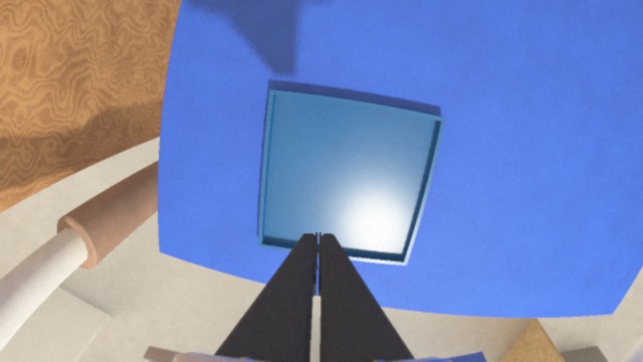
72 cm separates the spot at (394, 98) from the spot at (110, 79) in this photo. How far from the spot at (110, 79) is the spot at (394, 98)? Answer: 72 cm
